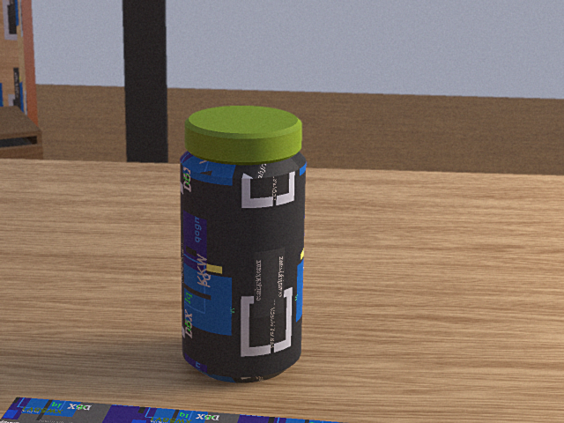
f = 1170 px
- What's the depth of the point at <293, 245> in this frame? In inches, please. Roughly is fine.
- Its depth is about 22 in.
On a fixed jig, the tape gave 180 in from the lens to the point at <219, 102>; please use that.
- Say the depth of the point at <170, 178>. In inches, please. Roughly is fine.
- 34 in from the camera.
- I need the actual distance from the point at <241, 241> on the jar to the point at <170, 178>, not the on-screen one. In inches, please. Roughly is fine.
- It comes to 13 in.
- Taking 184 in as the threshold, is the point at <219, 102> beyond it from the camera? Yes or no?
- no
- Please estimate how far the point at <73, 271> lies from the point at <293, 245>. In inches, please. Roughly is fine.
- I get 8 in.
